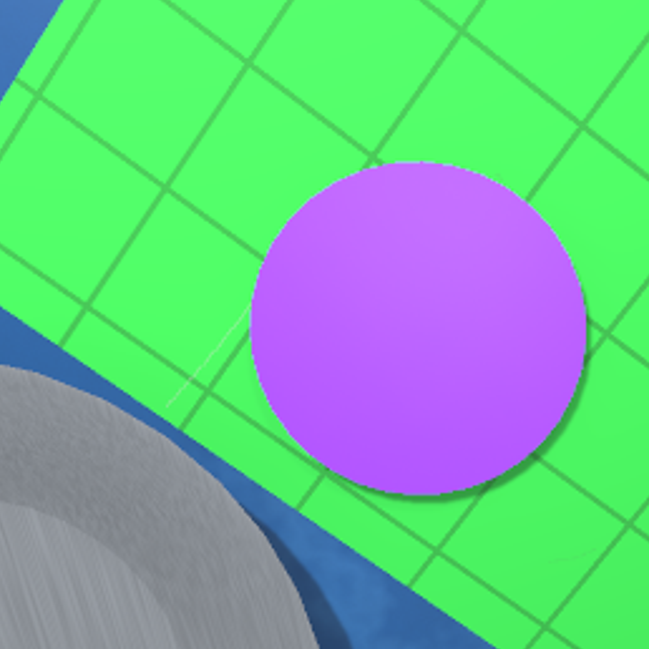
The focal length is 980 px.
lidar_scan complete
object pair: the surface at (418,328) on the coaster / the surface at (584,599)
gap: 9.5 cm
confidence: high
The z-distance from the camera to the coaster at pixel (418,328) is 26.9 cm.
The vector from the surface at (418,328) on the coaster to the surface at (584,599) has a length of 9.5 cm.
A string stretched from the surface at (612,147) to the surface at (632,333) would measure 5.1 cm.
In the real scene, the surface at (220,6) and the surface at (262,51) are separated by 1.5 cm, point to point.
